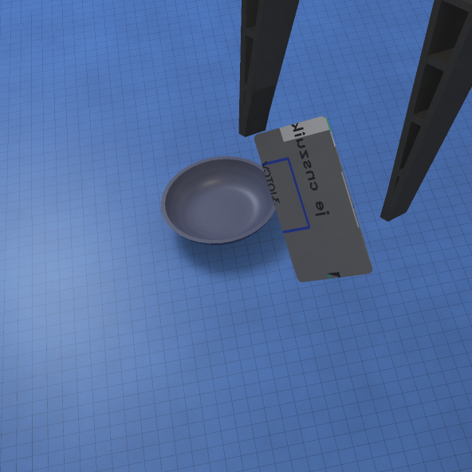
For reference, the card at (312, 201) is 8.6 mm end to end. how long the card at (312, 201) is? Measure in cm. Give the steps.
8.6 mm can't be right, so I'll go by the picture.
Distance: about 52.2 cm
Endpoints: (289, 125), (335, 277)
Apparent size = sqrt((335 - 289)^2 + (277 - 125)^2) = 159 px
Focal length: about 970 px
Physical size = distance * apparent size / focal length = 52.2 * 159 / 970 = 8.6 cm
